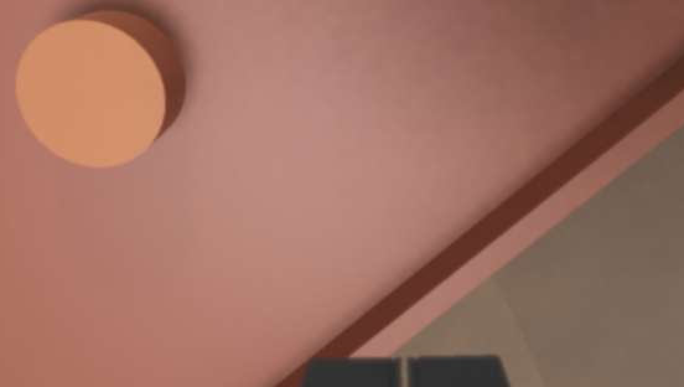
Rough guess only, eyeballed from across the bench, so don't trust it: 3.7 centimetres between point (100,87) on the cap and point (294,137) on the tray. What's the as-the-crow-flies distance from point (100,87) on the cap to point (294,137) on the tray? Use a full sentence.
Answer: The segment joining point (100,87) on the cap and point (294,137) on the tray has a length of 4.5 centimetres.
